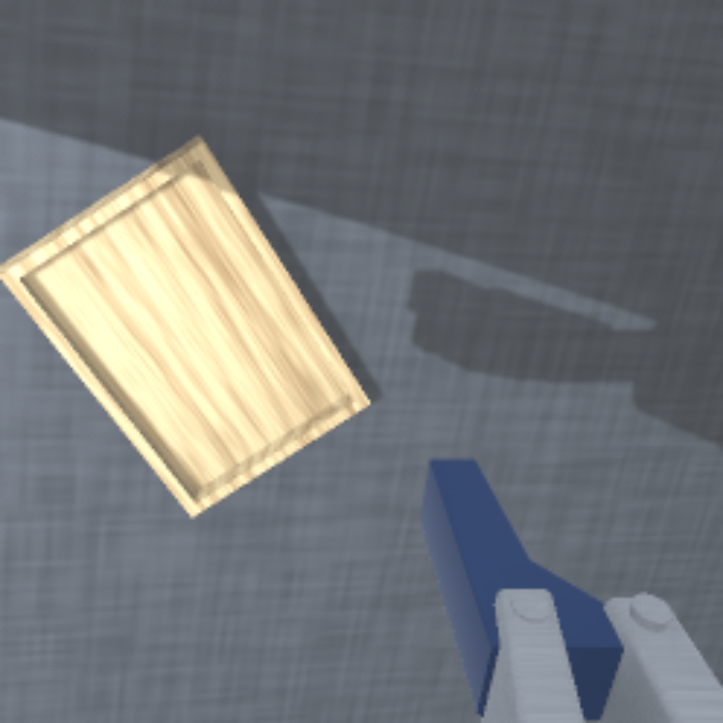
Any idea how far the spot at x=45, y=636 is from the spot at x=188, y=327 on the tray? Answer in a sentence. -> A string stretched from the spot at x=188, y=327 on the tray to the spot at x=45, y=636 would measure 14.7 centimeters.
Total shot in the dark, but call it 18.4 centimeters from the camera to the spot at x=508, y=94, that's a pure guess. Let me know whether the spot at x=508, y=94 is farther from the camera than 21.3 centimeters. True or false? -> true
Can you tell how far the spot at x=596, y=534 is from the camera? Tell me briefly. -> The spot at x=596, y=534 is at a depth of 41.9 centimeters.
